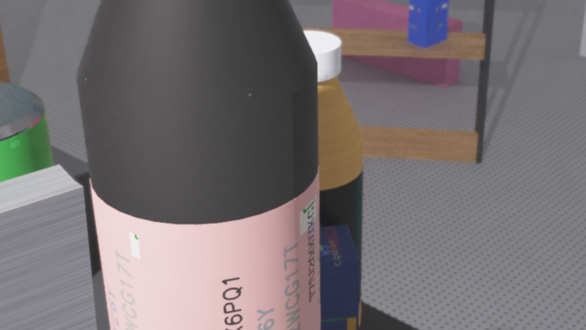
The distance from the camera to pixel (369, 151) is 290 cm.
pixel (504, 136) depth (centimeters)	299.1
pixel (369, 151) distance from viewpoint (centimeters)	290
